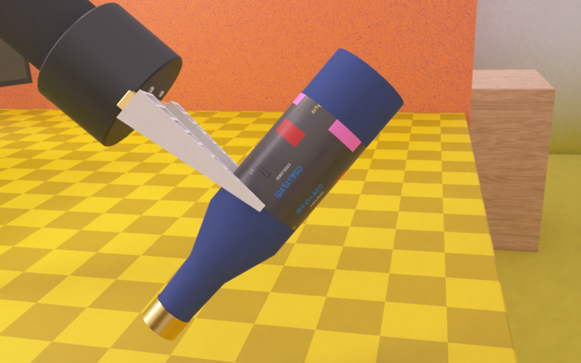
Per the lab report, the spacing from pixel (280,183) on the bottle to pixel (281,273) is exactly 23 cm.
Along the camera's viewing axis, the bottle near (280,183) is 38 cm out.
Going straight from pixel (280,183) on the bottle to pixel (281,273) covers 23 cm.
